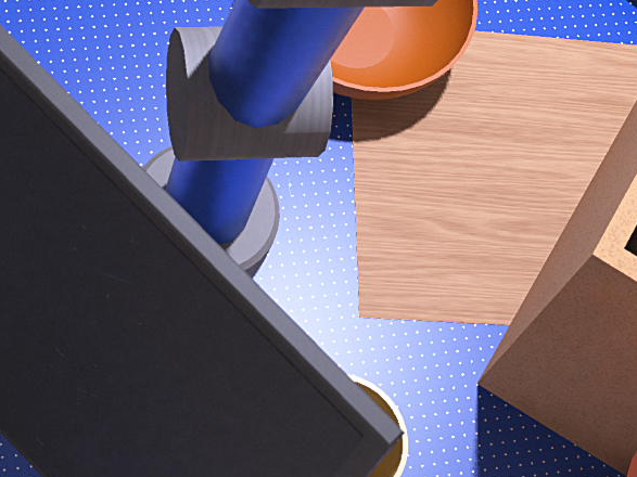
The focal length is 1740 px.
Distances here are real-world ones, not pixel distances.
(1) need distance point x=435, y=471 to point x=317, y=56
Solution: approx 363 millimetres
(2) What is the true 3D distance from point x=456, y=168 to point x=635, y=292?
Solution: Approximately 274 millimetres.
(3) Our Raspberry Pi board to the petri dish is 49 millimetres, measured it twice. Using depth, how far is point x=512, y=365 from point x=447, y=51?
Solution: They're about 239 millimetres apart.
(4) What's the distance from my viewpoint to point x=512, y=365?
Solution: That's 1103 millimetres.
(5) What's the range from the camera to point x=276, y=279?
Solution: Approximately 1149 millimetres.
